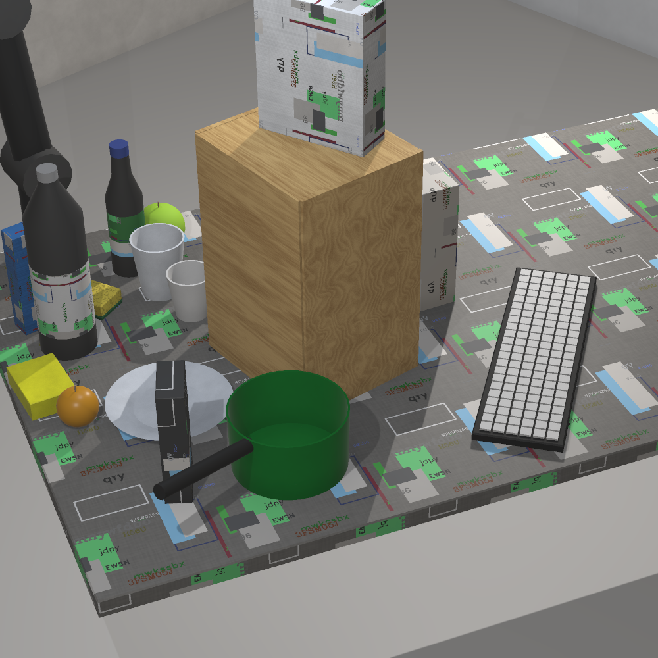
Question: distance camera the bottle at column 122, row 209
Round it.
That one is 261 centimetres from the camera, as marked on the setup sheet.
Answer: 261 centimetres

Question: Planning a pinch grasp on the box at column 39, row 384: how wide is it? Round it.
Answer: approx. 8 centimetres

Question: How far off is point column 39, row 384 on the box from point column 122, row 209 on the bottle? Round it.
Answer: approx. 35 centimetres

